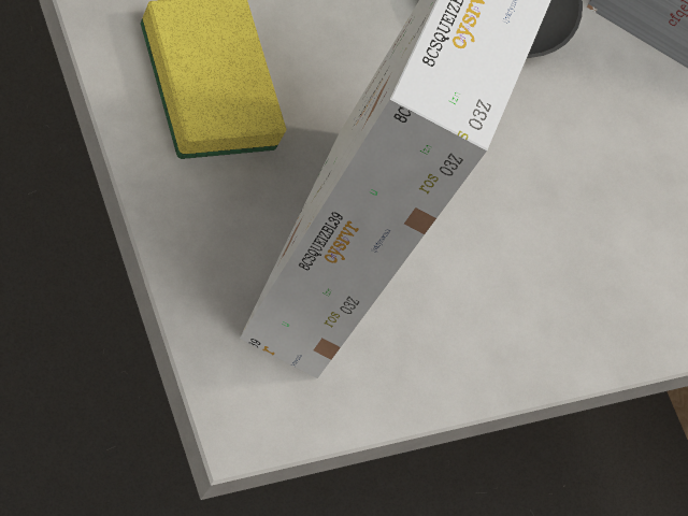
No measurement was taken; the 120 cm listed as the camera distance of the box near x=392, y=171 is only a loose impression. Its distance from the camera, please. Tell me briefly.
102.8 cm.

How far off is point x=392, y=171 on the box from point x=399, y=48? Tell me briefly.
Around 13 cm.

